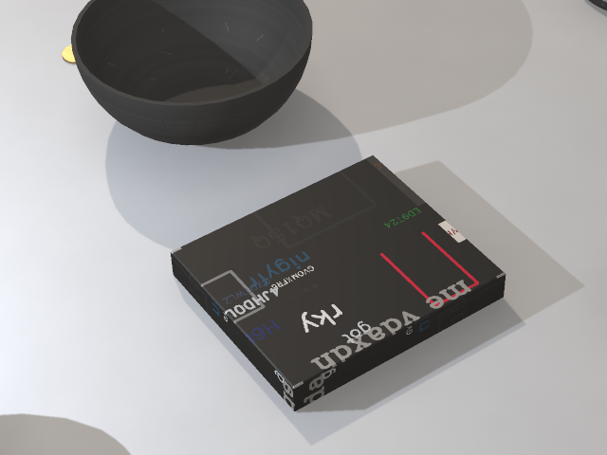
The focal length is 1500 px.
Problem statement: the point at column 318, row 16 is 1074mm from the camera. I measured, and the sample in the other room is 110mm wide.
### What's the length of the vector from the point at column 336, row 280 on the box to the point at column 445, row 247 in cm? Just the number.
6.8

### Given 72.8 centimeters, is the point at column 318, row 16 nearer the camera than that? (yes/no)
No

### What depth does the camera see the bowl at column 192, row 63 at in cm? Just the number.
102.7

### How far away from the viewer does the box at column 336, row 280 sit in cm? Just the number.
85.4

